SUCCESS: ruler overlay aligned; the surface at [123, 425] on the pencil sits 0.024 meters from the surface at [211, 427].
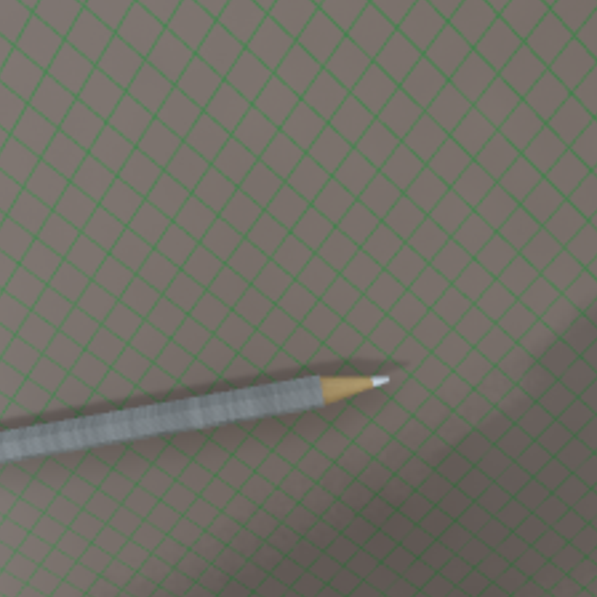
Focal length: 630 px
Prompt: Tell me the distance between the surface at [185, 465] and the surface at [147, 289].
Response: ~0.049 meters.

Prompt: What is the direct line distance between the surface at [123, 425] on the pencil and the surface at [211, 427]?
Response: 0.024 meters.

